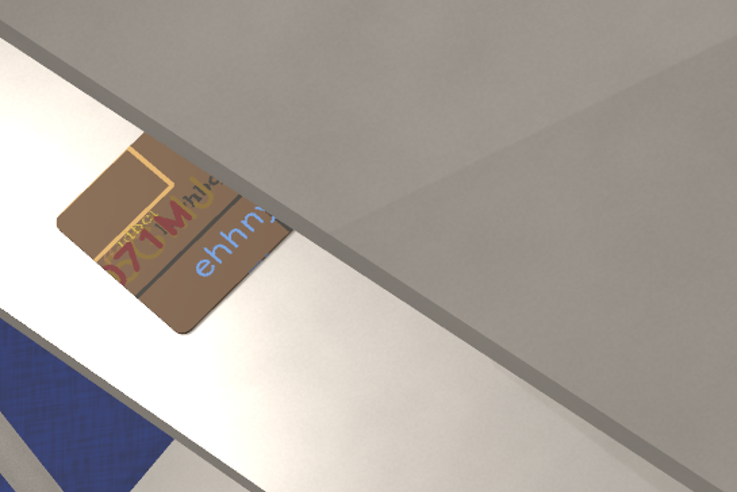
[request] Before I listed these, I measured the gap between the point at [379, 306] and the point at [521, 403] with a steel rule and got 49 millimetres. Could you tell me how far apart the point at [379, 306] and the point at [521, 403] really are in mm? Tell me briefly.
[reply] 49 mm
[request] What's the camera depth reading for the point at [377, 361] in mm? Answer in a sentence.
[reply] The camera is 1204 mm from the point at [377, 361].
